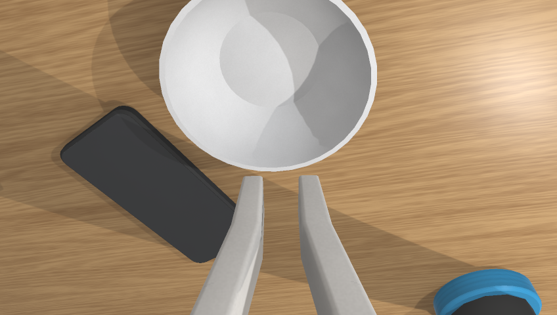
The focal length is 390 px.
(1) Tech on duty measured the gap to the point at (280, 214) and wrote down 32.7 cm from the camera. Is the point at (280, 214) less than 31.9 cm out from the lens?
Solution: No.
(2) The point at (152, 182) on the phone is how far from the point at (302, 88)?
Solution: 13.5 cm.
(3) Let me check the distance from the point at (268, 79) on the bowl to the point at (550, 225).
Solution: 26.9 cm.
